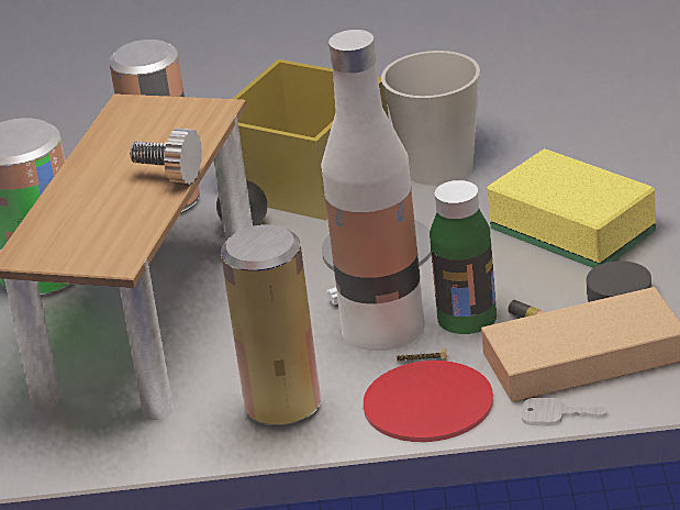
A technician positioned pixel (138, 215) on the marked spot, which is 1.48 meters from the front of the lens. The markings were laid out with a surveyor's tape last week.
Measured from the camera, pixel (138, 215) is 1.48 meters away.
